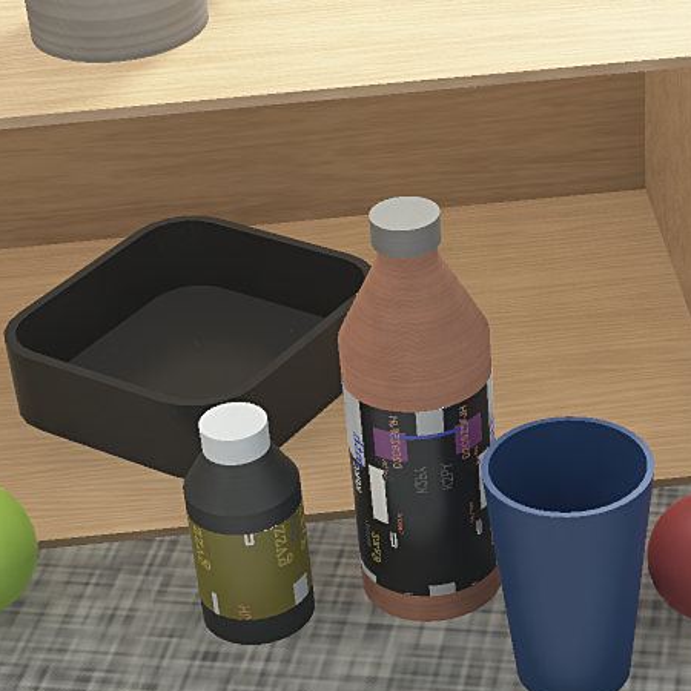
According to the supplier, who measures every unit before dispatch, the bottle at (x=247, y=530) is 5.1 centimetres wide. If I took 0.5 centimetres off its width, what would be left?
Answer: 4.6 centimetres
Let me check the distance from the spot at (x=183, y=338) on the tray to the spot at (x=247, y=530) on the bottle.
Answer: approx. 26.9 centimetres
